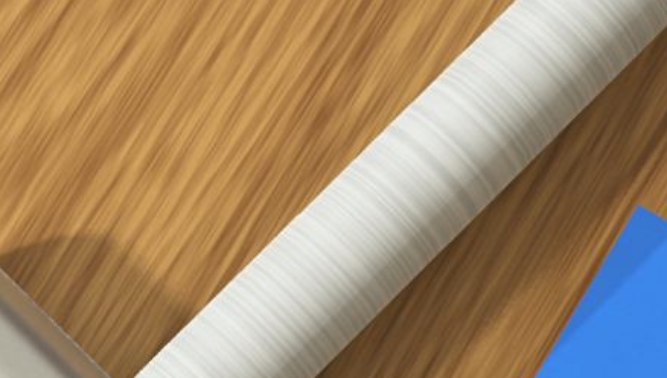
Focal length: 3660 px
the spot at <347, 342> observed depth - 711 mm.
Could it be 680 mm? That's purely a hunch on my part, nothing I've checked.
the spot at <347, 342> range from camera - 711 mm.
